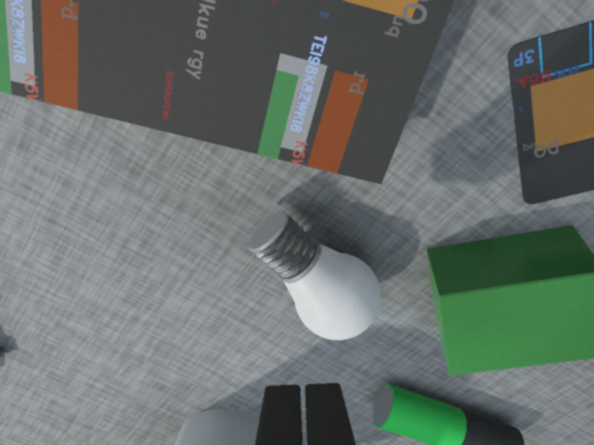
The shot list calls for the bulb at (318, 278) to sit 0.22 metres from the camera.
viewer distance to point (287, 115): 0.13 metres
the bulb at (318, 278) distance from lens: 0.16 metres
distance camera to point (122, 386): 0.23 metres
